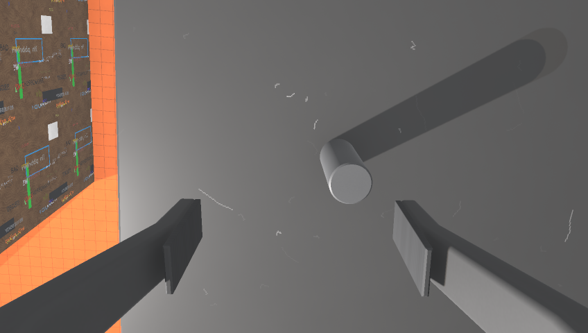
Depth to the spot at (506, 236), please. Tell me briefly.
About 33.1 centimetres.
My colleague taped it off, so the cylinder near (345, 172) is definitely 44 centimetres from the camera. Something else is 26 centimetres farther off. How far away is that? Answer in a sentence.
Going by the figure you gave, it's 70 centimetres.
